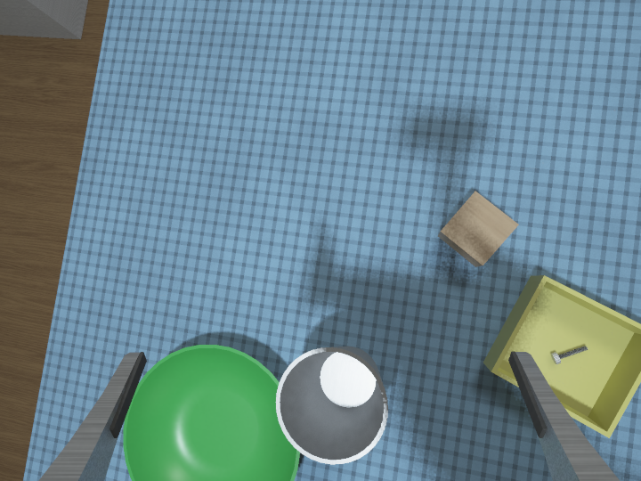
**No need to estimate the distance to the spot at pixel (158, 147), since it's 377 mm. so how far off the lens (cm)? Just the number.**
37.7

